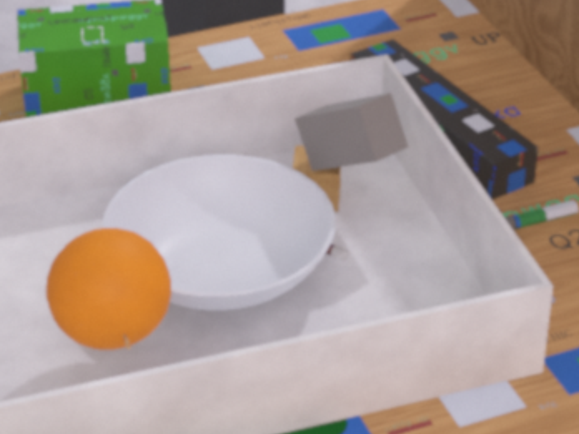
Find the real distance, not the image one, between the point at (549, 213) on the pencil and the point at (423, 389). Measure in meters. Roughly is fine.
I get 0.22 m.
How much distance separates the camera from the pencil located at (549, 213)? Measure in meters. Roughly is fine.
Estimated at 1.24 m.
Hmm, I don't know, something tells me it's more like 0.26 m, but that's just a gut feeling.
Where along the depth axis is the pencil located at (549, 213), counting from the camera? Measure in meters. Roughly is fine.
I'd say 1.24 m.
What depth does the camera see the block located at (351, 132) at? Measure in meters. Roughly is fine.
Approximately 1.17 m.
